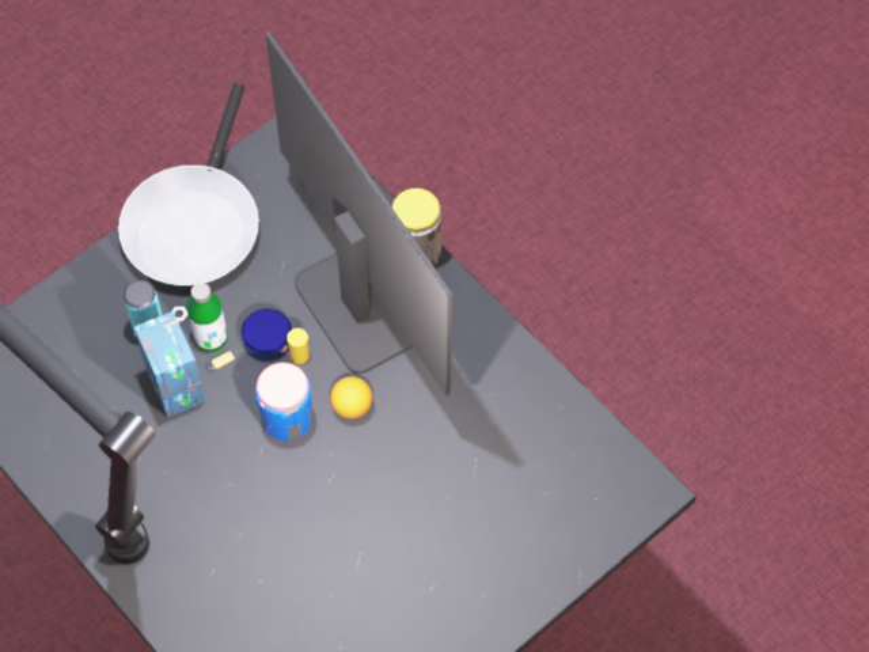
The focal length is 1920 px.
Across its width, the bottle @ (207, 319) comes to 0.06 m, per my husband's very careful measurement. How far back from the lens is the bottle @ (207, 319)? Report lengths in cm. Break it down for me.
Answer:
Actual span = 6.0 cm (given)
Edge pixels: (190, 321), (222, 314)
Span in pixels = sqrt((222 - 190)^2 + (321 - 314)^2) = 33 px
Depth = focal length * actual span / span in pixels = 1920 * 6.0 / 33 = 349.1 cm
